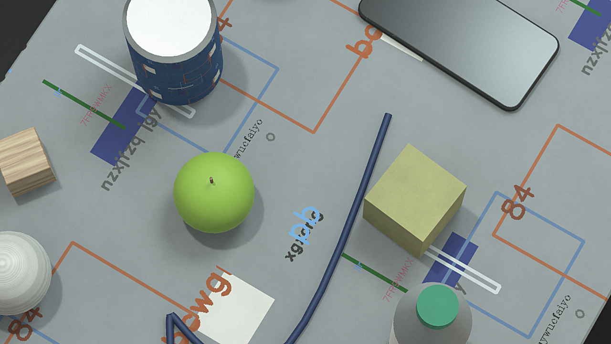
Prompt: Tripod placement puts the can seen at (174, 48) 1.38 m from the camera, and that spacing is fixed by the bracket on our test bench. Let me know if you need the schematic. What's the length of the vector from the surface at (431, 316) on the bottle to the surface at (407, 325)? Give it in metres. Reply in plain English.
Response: Between the surface at (431, 316) on the bottle and the surface at (407, 325), the distance is 0.04 m.

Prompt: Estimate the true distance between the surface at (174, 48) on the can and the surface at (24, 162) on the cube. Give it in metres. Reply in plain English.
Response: As the crow flies, the surface at (174, 48) on the can to the surface at (24, 162) on the cube is 0.16 m.

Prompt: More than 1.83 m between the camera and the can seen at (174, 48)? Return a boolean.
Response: False

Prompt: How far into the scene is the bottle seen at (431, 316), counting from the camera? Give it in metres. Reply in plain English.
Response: The z-distance from the camera to the bottle seen at (431, 316) is 1.26 m.

